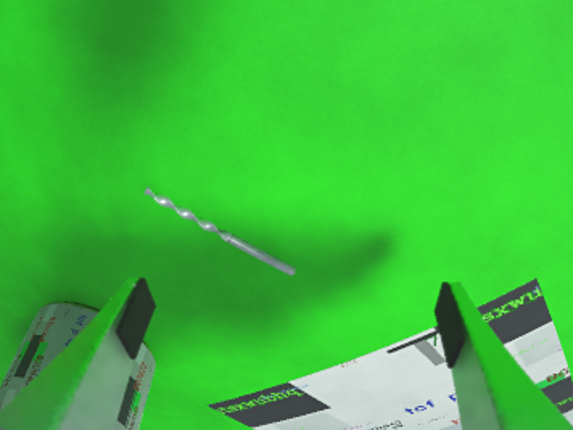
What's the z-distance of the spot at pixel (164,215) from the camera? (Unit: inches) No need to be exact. 6 in
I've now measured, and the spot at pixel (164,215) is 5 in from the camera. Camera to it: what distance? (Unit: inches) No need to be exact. 5 in
